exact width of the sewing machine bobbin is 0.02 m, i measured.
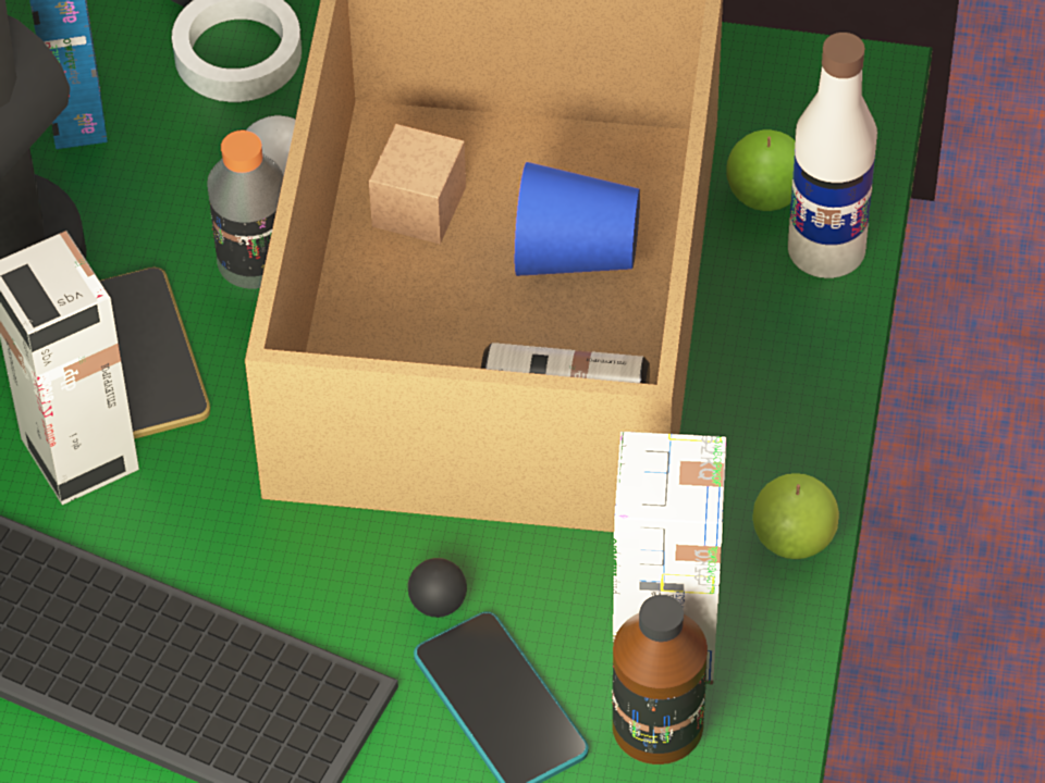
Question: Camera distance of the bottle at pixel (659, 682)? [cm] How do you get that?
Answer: Physical size ≈ 6.3 cm
Opposite edges: (613, 678), (706, 680)
Size in the image = sqrt((706 - 613)^2 + (680 - 678)^2) = 93 px
Focal length ≈ 3690 px
Depth = focal length * physical size / size in the image = 3690 * 6.3 / 93 = 250.0 cm
